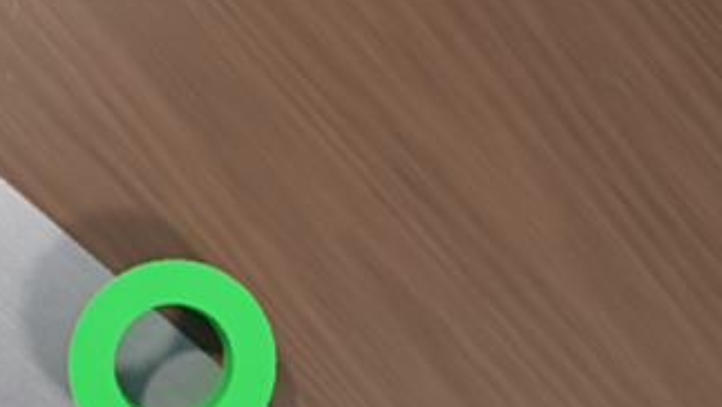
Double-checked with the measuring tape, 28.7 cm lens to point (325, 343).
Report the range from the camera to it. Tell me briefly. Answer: Depth: 28.7 cm.
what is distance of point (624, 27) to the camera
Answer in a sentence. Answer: The depth is 33.6 cm.
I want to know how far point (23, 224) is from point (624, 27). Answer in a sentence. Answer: I get 23.2 cm.
